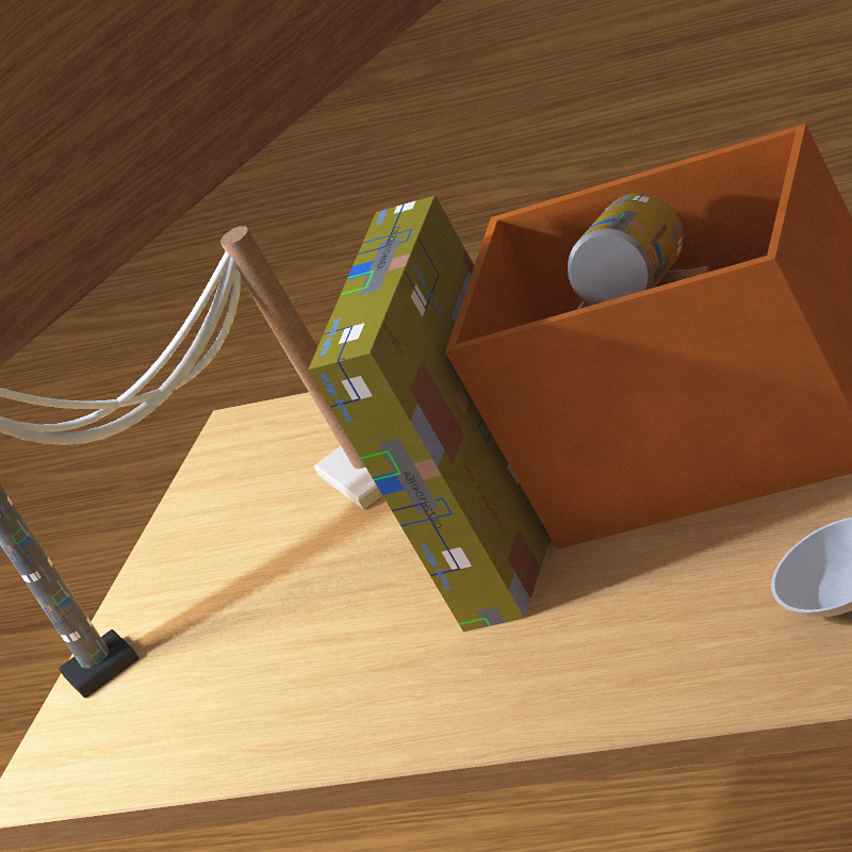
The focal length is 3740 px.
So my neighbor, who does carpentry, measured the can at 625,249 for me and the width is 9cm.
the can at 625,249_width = 9cm.
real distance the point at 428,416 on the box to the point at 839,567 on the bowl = 45cm.
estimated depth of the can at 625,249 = 384cm.
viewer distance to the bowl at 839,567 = 374cm.
